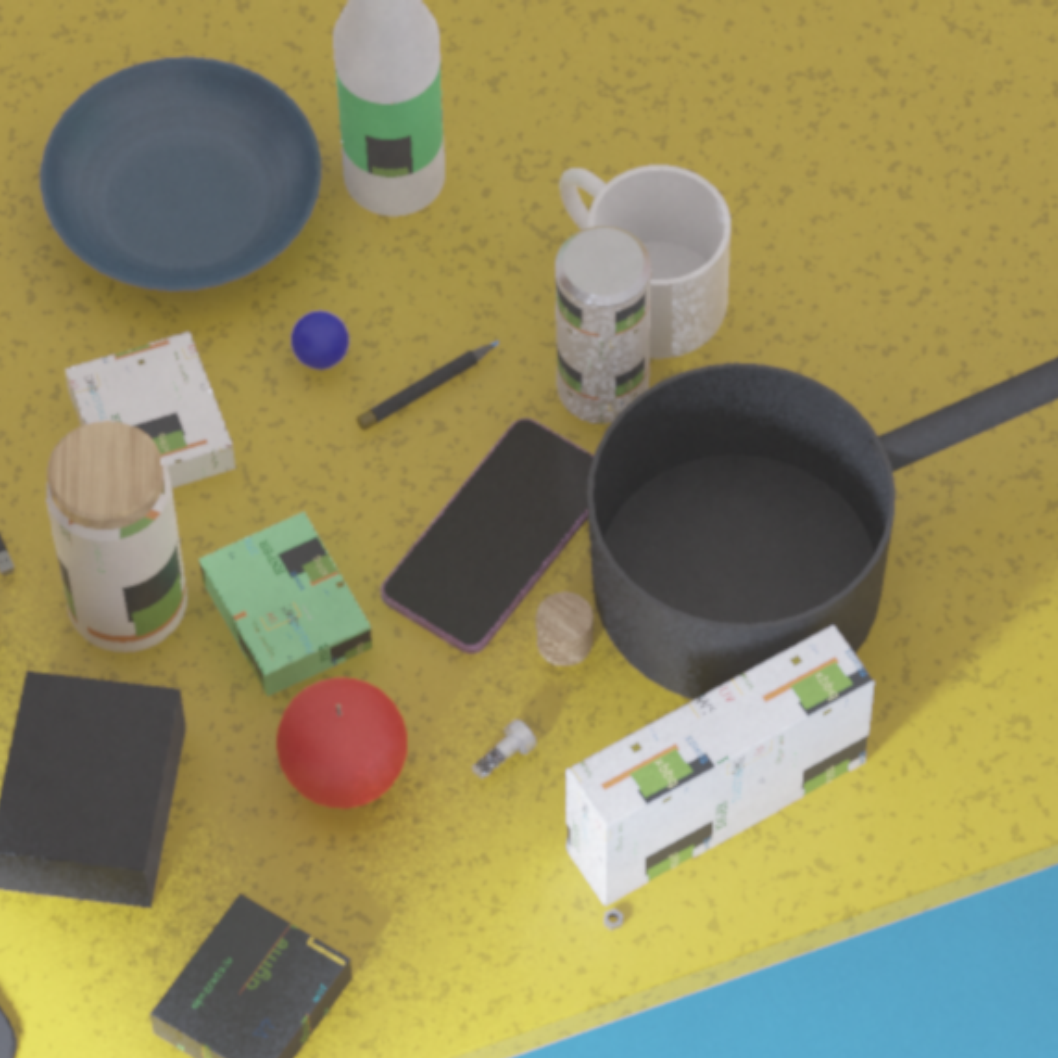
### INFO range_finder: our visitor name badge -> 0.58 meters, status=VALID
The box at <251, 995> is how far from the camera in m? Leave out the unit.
2.64

